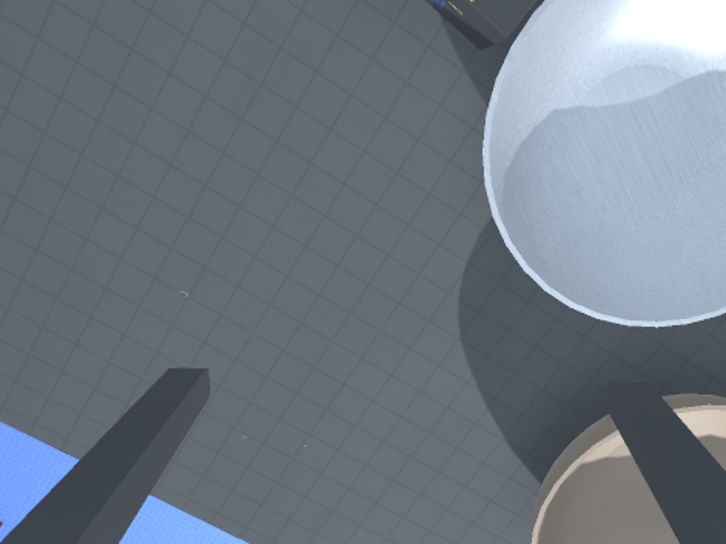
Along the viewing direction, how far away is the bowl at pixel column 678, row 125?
It's roughly 305 mm from the lens.
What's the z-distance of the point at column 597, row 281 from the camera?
Looks like 306 mm.
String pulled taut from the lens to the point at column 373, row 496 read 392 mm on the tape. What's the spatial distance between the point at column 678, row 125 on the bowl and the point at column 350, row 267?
199 mm
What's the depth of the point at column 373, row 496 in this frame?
The answer is 392 mm.
